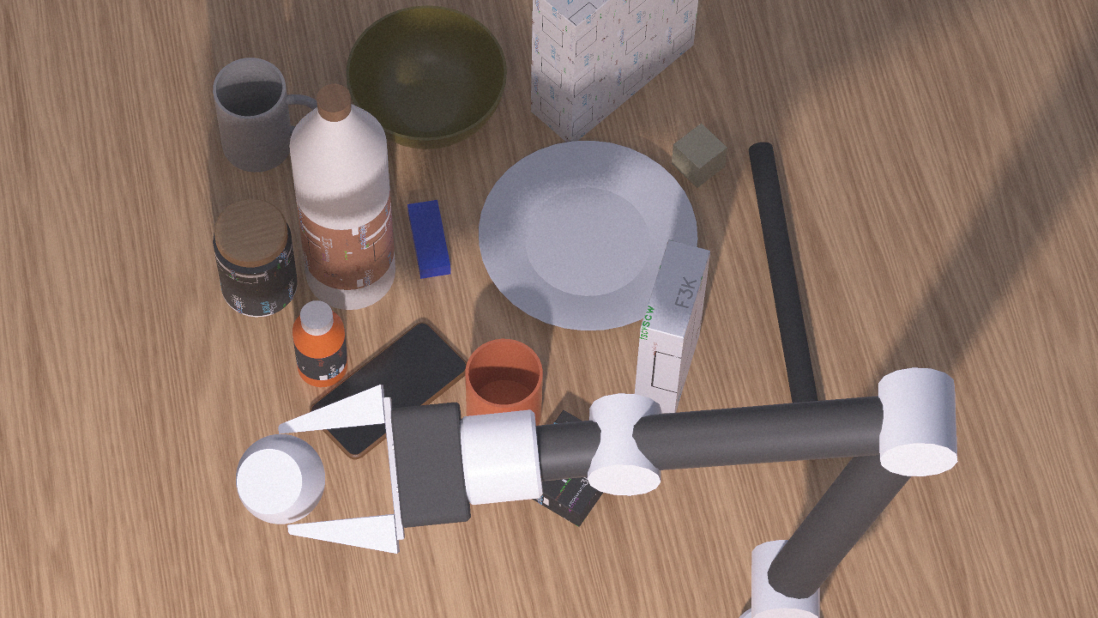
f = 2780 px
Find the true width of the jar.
0.2 ft

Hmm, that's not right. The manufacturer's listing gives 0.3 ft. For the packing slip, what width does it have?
0.3 ft

